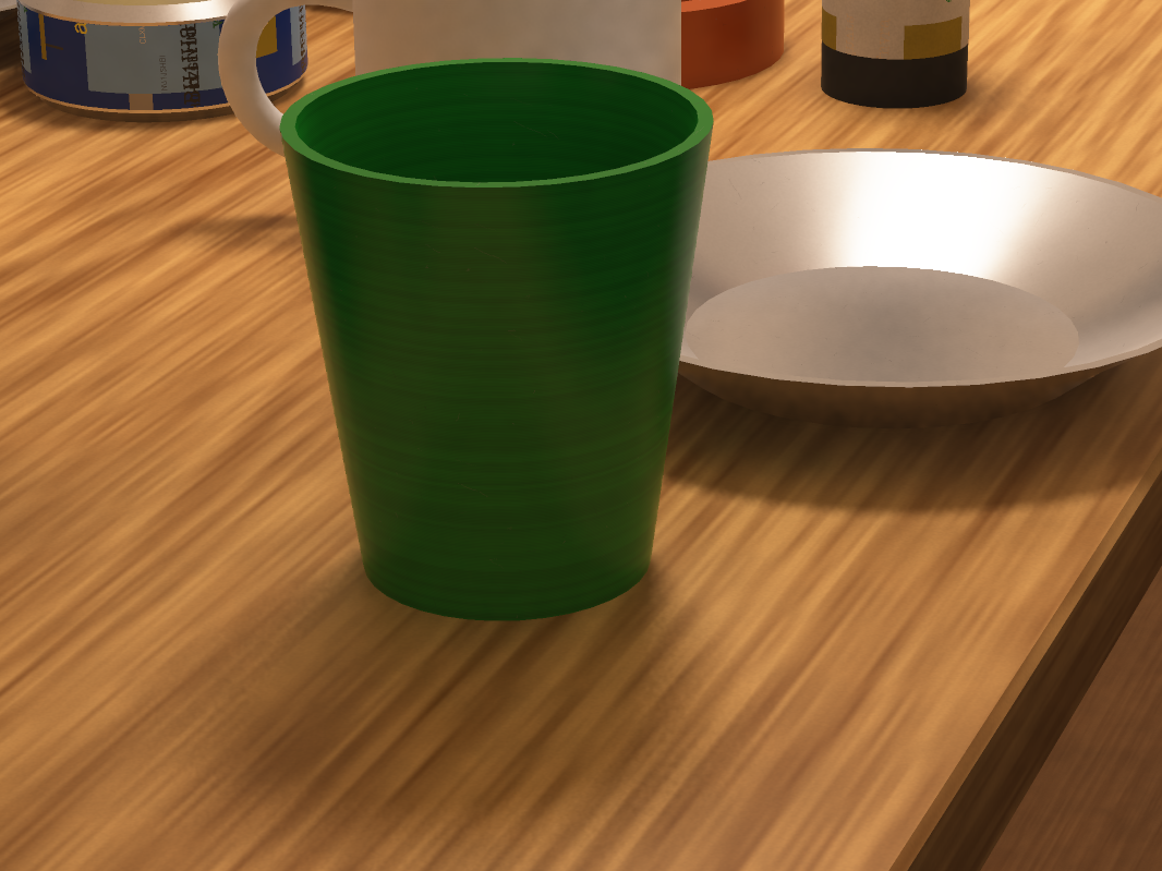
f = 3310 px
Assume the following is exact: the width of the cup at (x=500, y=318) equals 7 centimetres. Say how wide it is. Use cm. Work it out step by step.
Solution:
Physical size ≈ 7.0 cm (given)
No estimate is needed, so the answer is 7.0 cm.
